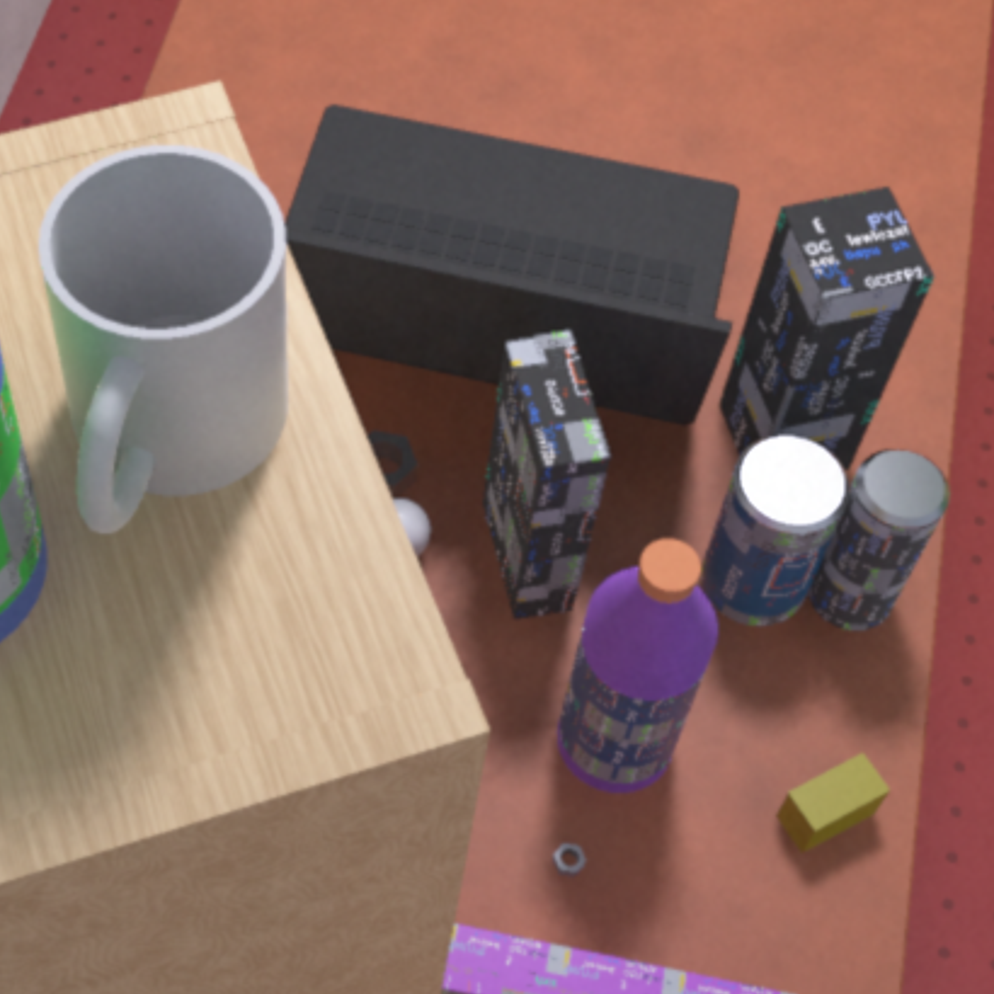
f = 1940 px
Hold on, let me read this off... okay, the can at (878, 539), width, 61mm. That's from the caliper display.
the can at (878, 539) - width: 61mm
